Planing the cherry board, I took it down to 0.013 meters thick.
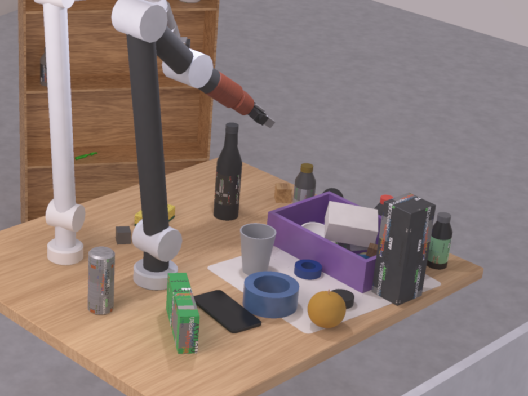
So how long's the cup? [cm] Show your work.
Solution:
Depth ≈ 268.8 cm
Edge pixels: (257, 223), (260, 271)
Size in pixels = √((260 − 257)² + (271 − 223)²) = 48 px
Focal length ≈ 1240 px
True size = depth × size in pixels / focal length = 268.8 × 48 / 1240 = 10.4 cm
